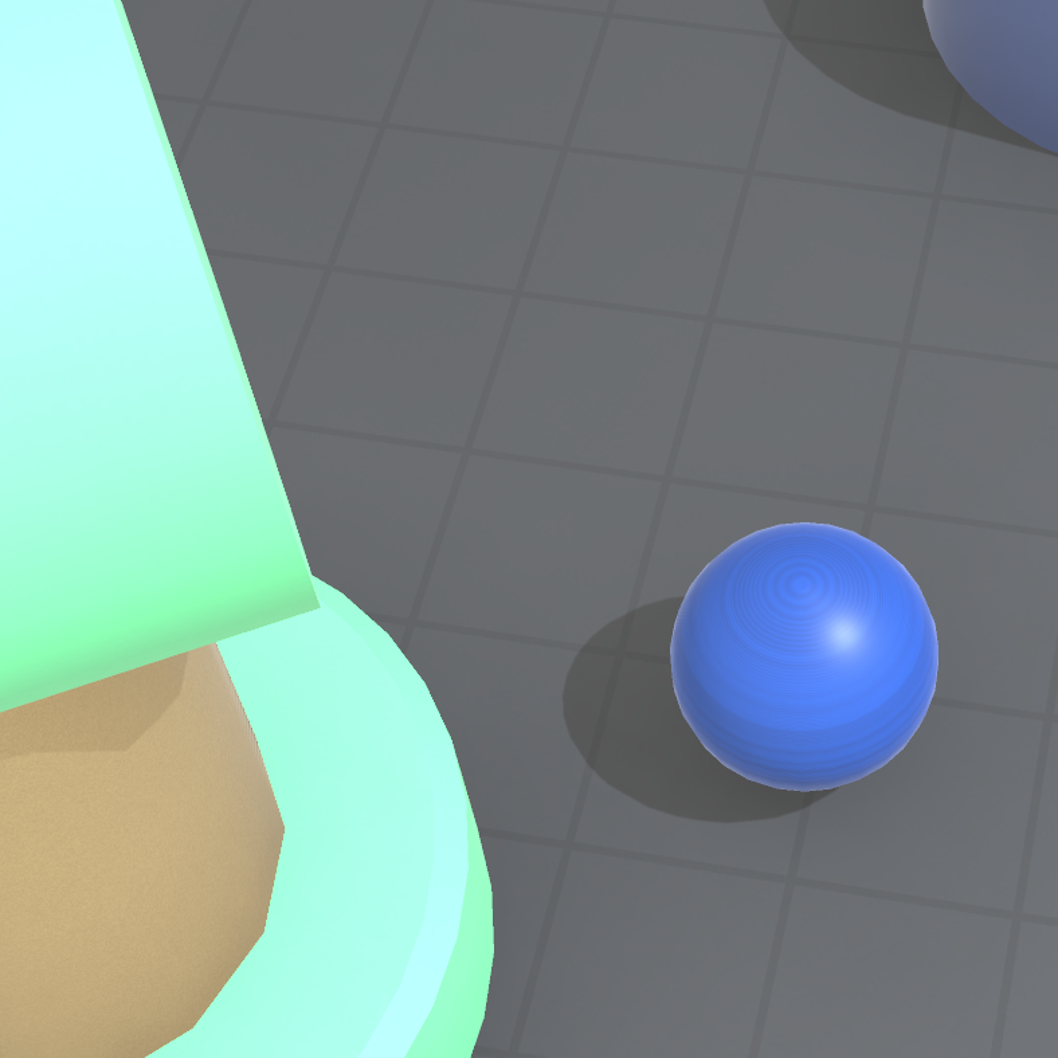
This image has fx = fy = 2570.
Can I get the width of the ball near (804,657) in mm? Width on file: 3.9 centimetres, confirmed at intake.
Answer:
39 millimeters
